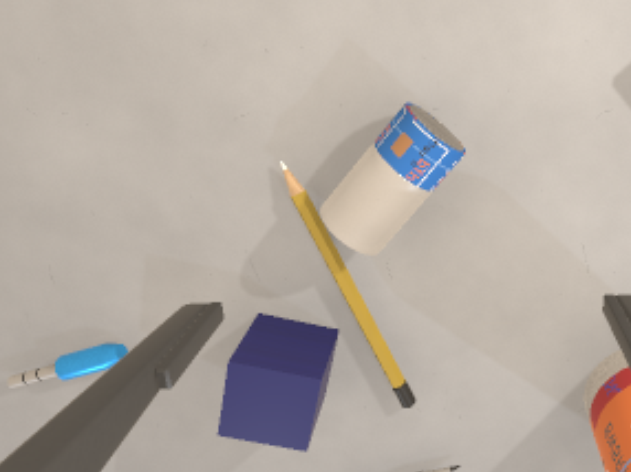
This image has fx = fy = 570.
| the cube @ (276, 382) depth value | 27 cm. |
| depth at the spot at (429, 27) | 24 cm. |
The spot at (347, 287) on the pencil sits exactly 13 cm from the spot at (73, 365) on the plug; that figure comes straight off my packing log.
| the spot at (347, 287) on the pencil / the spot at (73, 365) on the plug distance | 13 cm. |
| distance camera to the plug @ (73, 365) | 30 cm. |
